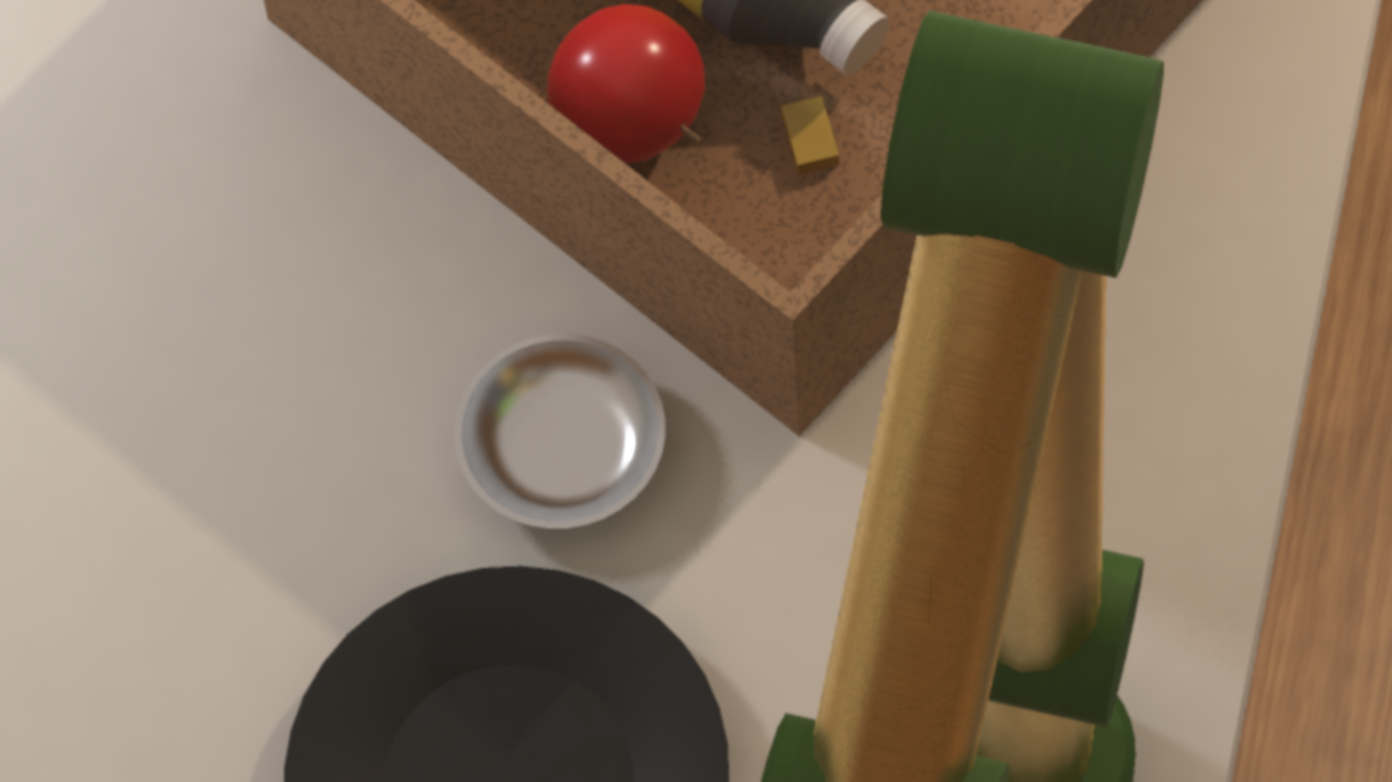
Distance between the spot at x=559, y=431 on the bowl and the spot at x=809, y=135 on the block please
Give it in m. Somewhere around 0.17 m.
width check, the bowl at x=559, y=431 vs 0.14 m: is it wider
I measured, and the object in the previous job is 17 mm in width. no
